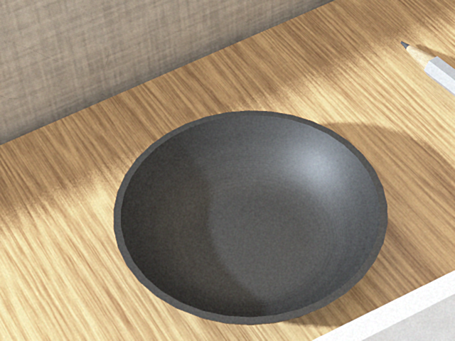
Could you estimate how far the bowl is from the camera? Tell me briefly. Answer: Maybe 411 mm.
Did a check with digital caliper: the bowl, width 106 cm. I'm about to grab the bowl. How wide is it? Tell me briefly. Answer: It looks closer to 106 mm, so I'd double-check that 106 cm.
